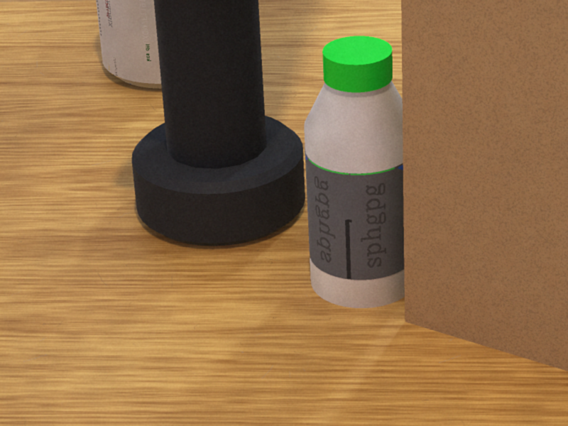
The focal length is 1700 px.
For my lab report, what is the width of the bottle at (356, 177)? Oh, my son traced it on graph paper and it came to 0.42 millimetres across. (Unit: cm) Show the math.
0.42 millimetres can't be right, so I'll go by the picture.
Distance ≈ 74.4 cm
Endpoints: (306, 172), (402, 171)
Span in pixels = √((402 − 306)² + (172 − 171)²) = 96 px
True span = distance × span in pixels / focal length = 74.4 × 96 / 1700 = 4.2 cm
